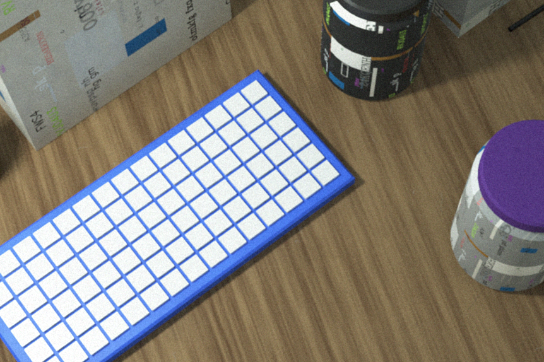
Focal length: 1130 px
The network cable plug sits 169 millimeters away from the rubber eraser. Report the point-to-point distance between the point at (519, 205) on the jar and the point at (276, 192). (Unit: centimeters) 21.7 centimetres
